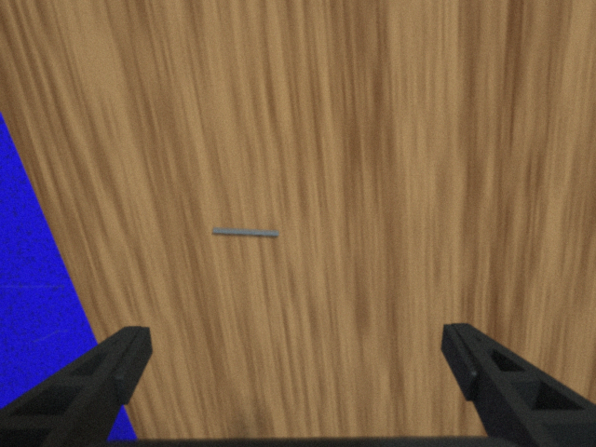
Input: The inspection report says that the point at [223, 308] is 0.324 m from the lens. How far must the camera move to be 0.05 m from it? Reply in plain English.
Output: It works out to 0.274 m.
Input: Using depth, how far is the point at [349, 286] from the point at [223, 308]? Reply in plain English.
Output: Going straight from the point at [349, 286] to the point at [223, 308] covers 0.088 m.
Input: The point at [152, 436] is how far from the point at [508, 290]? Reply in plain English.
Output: The point at [508, 290] and the point at [152, 436] are 0.286 m apart.
